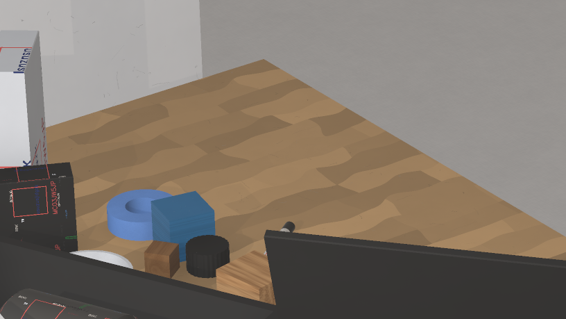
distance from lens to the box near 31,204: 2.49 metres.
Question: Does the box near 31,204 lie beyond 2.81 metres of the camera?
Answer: no

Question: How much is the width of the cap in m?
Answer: 0.03

